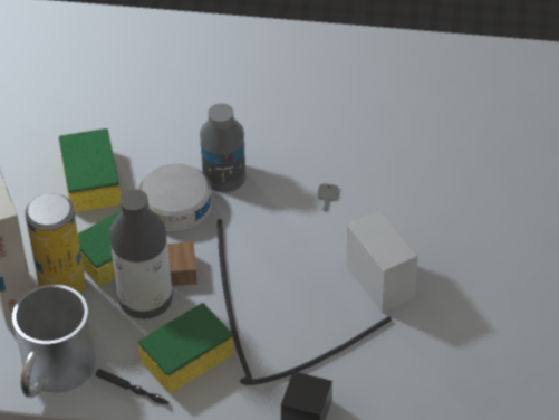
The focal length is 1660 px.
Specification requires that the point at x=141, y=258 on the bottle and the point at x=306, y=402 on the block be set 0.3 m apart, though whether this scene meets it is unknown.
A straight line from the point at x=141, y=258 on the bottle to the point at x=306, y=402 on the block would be 0.24 m long.
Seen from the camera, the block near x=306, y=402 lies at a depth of 1.74 m.
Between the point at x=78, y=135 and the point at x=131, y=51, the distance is 0.2 m.
